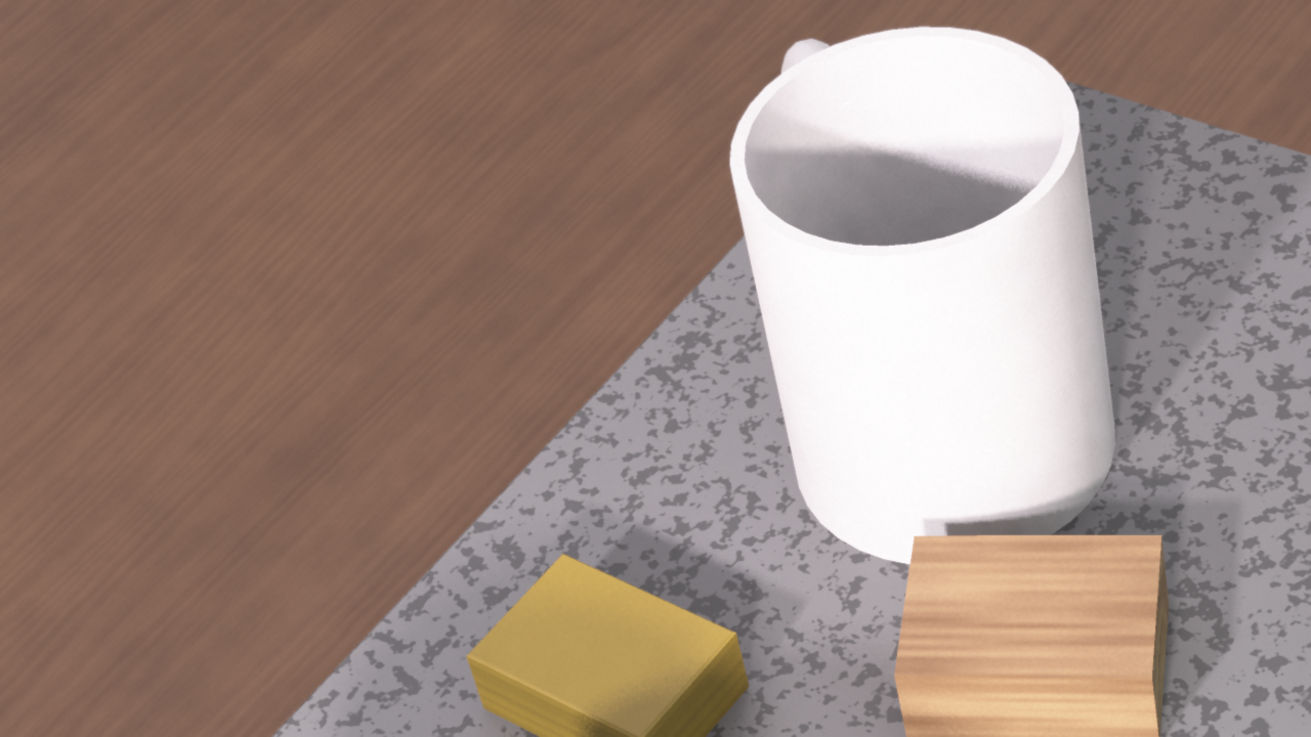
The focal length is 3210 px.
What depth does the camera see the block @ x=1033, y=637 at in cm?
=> 66
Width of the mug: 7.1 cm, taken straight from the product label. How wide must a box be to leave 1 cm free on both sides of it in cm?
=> 9.1
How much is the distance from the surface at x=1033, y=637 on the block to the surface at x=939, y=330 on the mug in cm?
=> 6.6
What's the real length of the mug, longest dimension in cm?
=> 11
